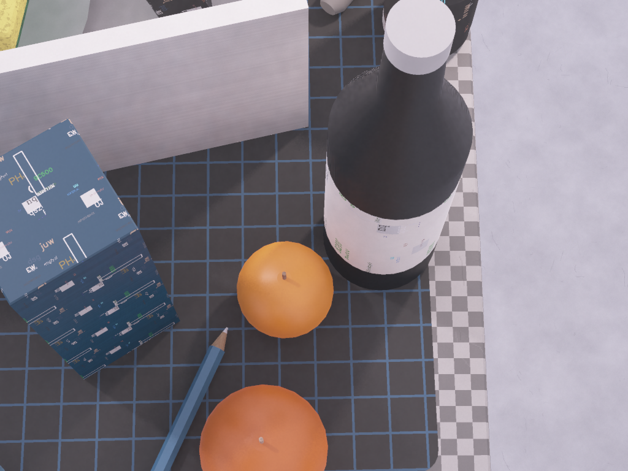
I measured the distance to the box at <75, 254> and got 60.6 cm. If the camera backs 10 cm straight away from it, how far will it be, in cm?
70.6 cm
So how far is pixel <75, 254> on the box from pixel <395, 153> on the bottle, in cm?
17.5 cm
